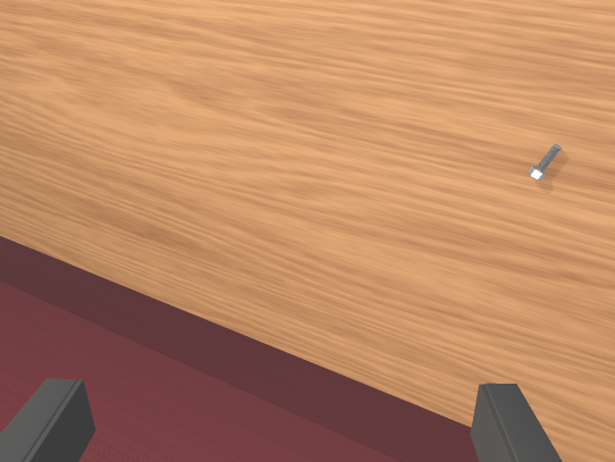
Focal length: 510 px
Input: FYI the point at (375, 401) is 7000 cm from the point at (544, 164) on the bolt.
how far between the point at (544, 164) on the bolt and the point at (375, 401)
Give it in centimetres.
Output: 7000 cm can't be right. It looks like about 59.2 cm.
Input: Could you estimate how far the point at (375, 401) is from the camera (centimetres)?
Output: 83.1 cm
